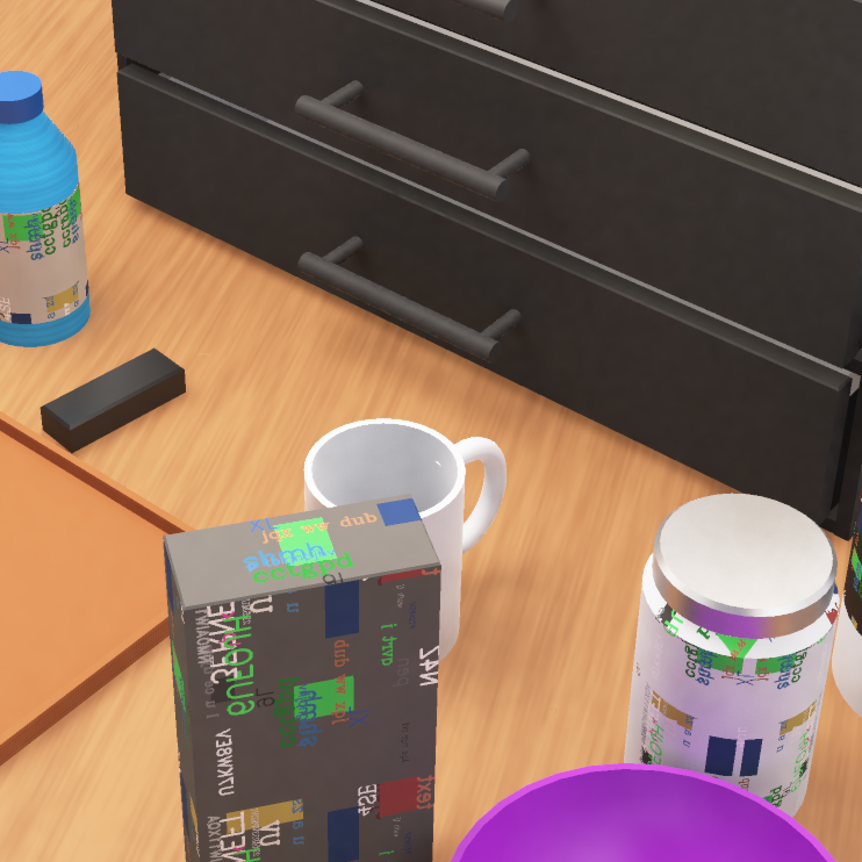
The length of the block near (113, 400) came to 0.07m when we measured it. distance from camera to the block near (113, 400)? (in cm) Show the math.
Real size ≈ 7.0 cm, as given
Endpoints: (48, 434), (179, 366)
Size in pixels = √((179 − 48)² + (434 − 366)²) = 148 px
Focal length ≈ 2140 px
Depth = focal length × real size / size in pixels = 2140 × 7.0 / 148 = 101.2 cm
